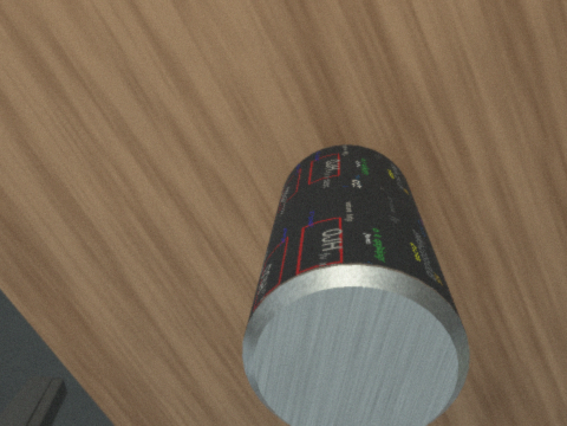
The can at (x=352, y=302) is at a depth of 130 millimetres.
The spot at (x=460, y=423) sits 303 millimetres from the camera.
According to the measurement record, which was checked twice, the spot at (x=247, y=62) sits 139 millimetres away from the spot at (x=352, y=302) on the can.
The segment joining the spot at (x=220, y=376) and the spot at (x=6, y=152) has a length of 180 millimetres.
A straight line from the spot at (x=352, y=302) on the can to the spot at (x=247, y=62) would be 139 millimetres long.
